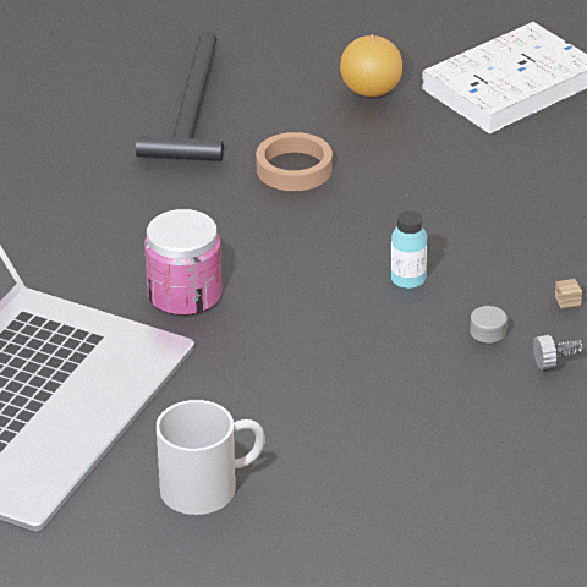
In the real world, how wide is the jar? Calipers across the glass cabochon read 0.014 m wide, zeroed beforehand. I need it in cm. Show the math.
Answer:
Depth: about 284.1 cm
Edge pixels: (145, 264), (220, 260)
Size in the image = sqrt((220 - 145)^2 + (264 - 260)^2) = 75 px
Focal length: about 2430 px
Actual size = depth * size in the image / focal length = 284.1 * 75 / 2430 = 8.8 cm
